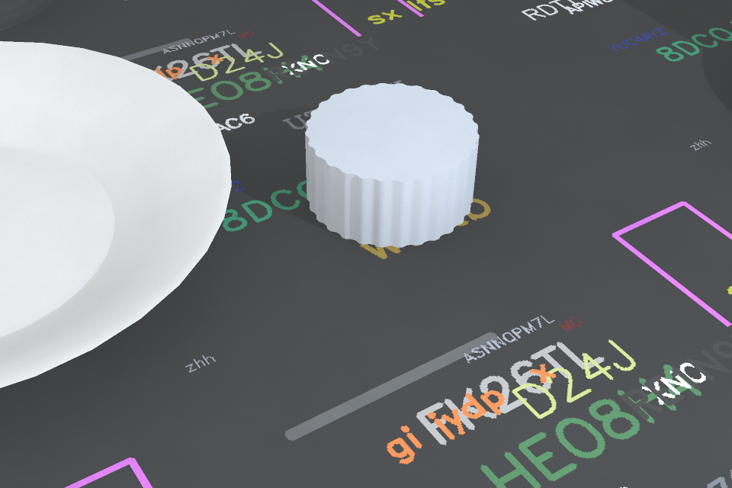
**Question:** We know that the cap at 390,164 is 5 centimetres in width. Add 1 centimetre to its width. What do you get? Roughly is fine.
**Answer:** 6 centimetres

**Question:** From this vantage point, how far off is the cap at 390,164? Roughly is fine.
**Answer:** 30 centimetres

